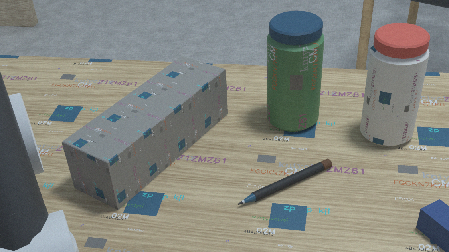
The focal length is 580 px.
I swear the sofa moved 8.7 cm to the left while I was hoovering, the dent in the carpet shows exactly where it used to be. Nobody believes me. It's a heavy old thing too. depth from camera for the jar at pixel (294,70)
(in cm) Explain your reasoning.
Real span ≈ 14.2 cm
Edge pixels: (294, 131), (295, 11)
Apparent span = √((295 − 294)² + (131 − 11)²) = 120 px
Distance from the camera = focal length × real span / apparent span = 580 × 14.2 / 120 = 68.6 cm
